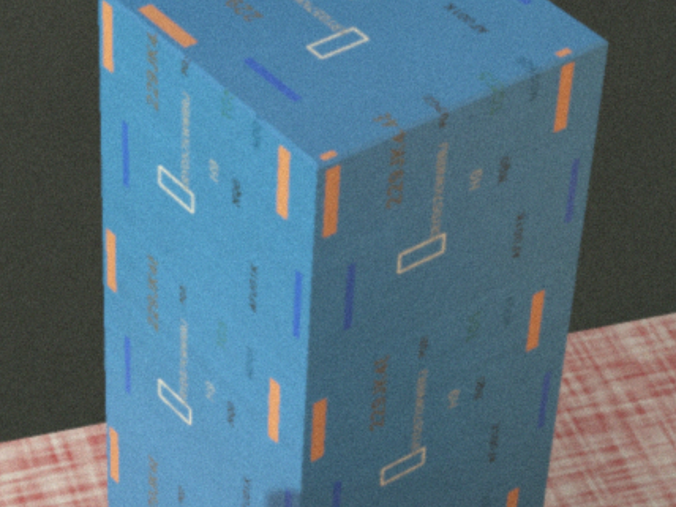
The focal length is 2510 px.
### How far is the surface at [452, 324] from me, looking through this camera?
Around 49.9 cm

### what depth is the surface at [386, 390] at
Around 49.6 cm

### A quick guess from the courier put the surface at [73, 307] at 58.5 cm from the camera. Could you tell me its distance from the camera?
Around 110.7 cm

